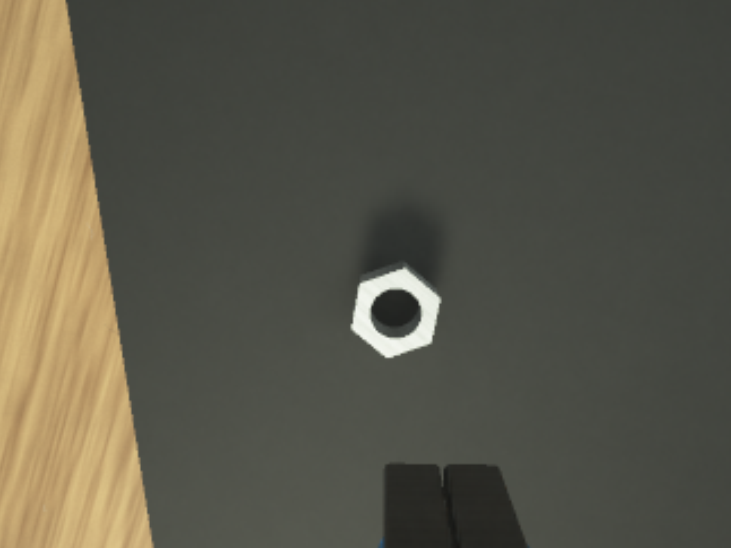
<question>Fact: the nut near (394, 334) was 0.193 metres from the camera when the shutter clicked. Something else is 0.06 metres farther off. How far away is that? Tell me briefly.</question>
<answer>That would be 0.253 metres.</answer>
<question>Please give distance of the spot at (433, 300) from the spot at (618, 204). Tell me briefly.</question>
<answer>I get 0.061 metres.</answer>
